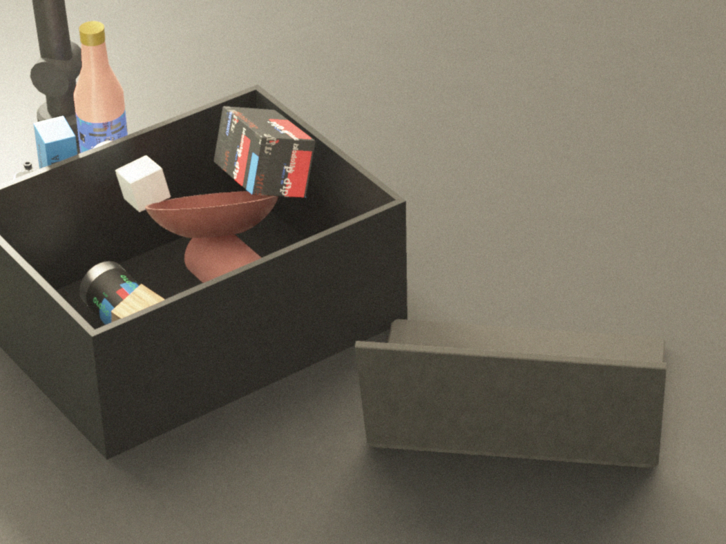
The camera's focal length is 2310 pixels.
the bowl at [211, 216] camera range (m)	2.54
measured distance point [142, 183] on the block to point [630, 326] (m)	0.58
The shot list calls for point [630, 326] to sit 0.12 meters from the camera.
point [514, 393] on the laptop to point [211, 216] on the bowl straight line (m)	0.42
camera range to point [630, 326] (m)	2.64
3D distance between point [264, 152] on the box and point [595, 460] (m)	0.5
